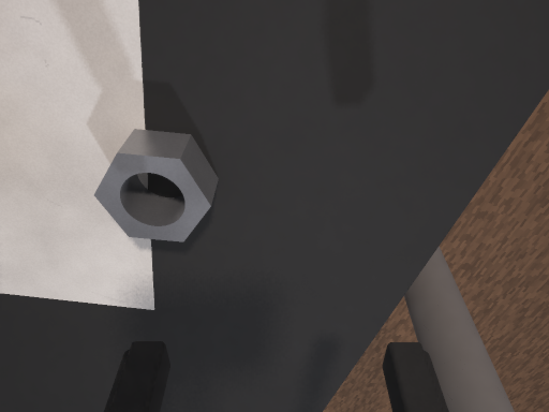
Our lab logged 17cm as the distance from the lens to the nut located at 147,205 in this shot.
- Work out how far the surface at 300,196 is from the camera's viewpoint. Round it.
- 18cm.
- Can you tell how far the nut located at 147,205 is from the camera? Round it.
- 17cm.
